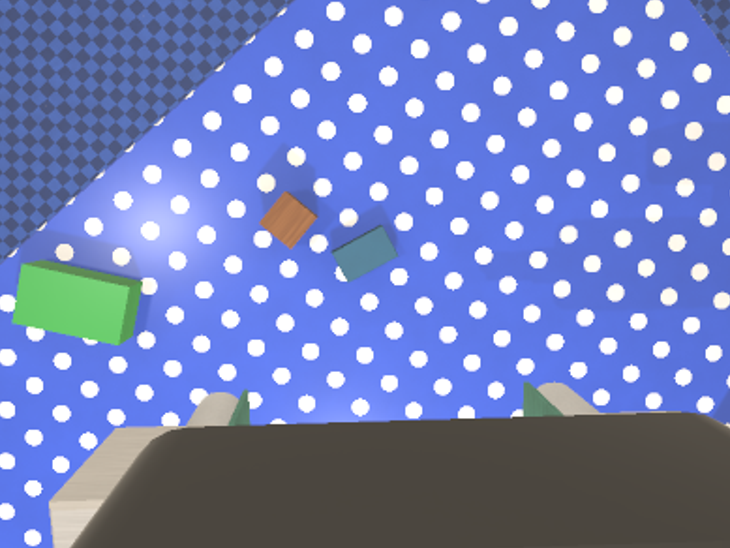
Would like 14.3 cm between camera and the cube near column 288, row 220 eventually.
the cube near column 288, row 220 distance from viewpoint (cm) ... 35.9
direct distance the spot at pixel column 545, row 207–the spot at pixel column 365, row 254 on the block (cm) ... 17.1
